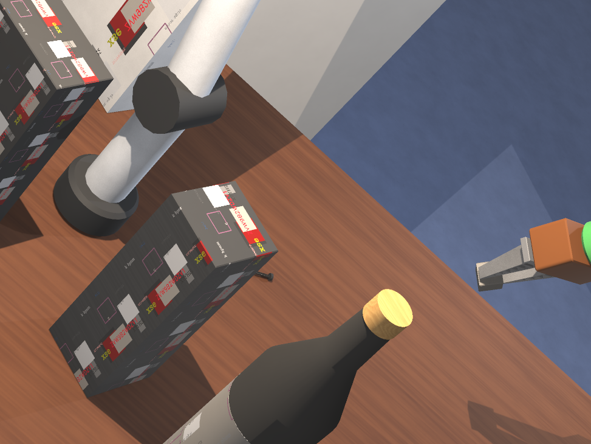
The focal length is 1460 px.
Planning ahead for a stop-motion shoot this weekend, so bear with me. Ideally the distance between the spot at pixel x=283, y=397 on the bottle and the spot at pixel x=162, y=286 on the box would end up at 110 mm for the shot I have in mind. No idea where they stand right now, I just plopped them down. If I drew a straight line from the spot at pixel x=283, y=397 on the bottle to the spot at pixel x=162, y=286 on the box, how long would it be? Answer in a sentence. Taking depth into account, the spot at pixel x=283, y=397 on the bottle and the spot at pixel x=162, y=286 on the box are 143 mm apart.
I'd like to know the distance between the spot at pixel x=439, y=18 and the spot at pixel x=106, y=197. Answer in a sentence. The vector from the spot at pixel x=439, y=18 to the spot at pixel x=106, y=197 has a length of 2218 mm.
